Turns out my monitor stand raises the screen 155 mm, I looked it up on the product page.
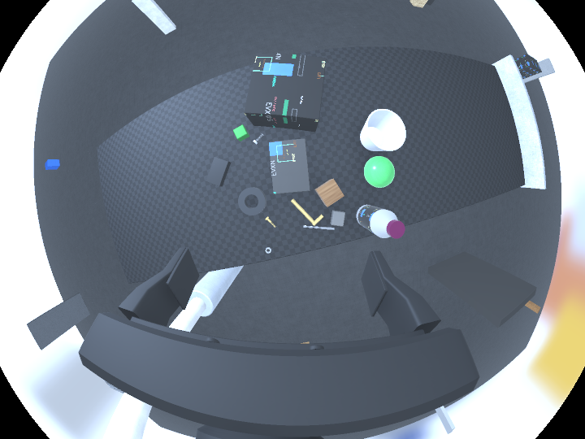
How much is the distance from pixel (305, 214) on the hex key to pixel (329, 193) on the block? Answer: 78 mm
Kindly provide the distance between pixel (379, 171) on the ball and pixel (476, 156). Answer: 402 mm
